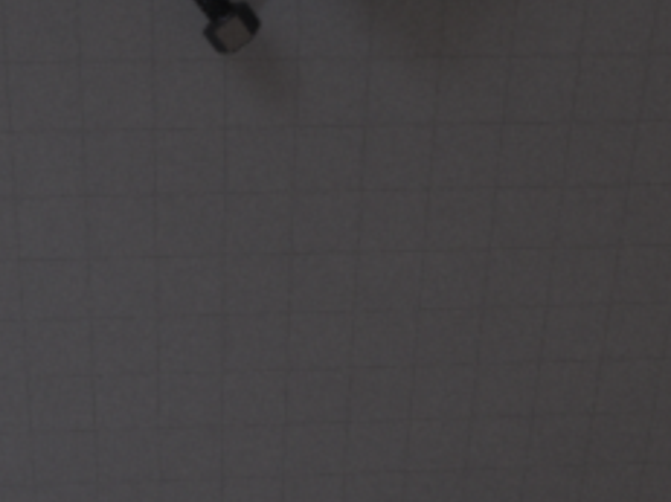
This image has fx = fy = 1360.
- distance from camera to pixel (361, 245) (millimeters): 404
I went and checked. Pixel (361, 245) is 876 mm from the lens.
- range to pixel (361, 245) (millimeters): 876
